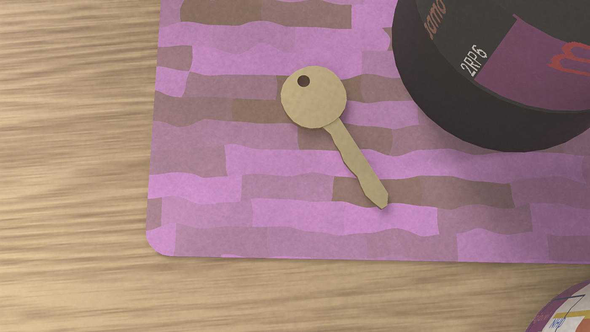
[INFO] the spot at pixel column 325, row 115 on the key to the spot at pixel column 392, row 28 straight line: 3.7 centimeters
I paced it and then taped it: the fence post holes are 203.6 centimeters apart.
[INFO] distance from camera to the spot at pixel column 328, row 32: 23.3 centimeters
